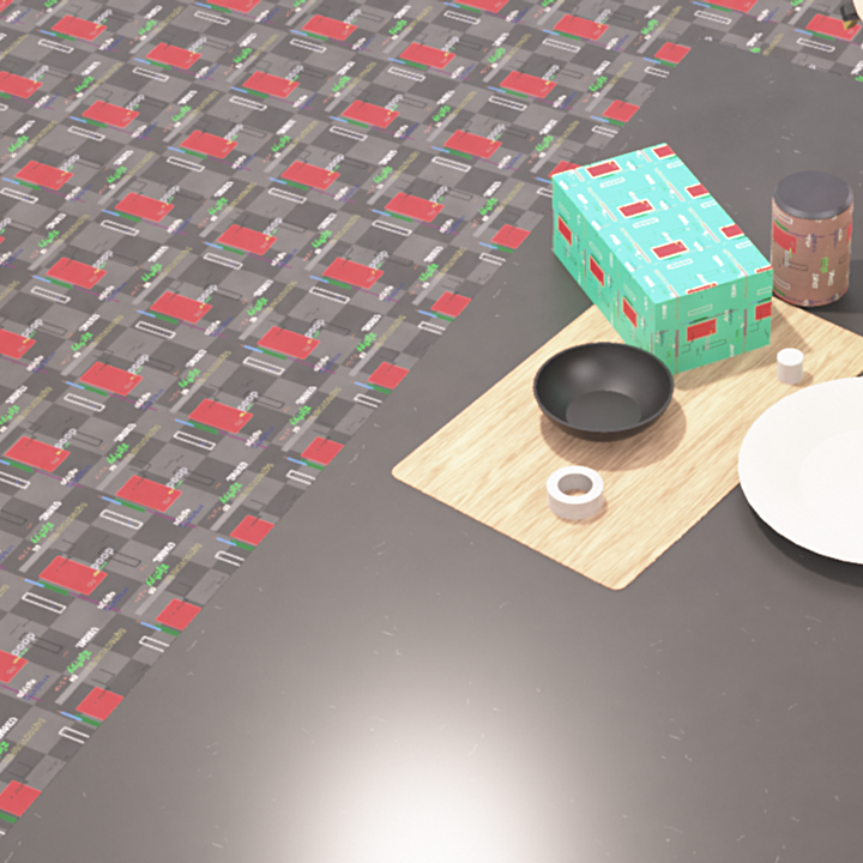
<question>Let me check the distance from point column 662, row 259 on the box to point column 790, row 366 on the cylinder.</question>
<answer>0.15 m</answer>
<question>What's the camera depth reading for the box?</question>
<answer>2.94 m</answer>
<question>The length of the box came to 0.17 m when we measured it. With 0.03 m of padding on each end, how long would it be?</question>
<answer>0.23 m</answer>
